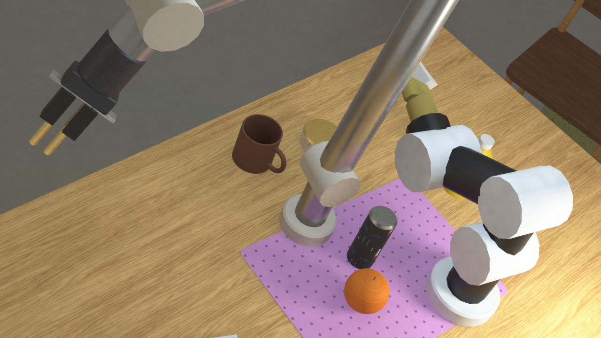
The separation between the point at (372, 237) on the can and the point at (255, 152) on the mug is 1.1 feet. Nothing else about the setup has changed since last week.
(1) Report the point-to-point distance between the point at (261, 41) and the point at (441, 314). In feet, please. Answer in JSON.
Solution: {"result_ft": 7.9}
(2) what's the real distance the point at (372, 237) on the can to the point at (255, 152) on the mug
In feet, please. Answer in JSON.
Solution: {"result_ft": 1.1}
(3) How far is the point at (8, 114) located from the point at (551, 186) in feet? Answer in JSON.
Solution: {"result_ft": 7.7}
